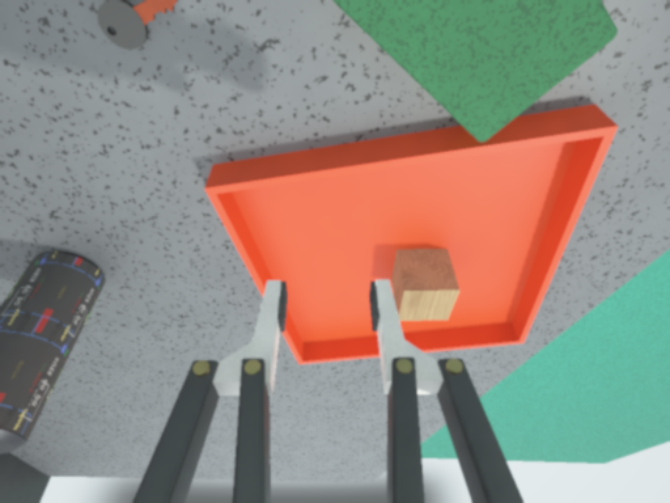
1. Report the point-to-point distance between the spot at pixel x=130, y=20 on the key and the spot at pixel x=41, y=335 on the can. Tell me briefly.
Around 21 centimetres.
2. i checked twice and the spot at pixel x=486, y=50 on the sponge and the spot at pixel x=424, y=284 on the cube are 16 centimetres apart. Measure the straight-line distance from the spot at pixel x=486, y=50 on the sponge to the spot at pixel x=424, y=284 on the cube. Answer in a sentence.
I get 16 centimetres.
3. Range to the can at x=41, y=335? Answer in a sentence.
That's 26 centimetres.
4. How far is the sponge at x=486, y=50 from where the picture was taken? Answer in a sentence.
The camera is 17 centimetres from the sponge at x=486, y=50.
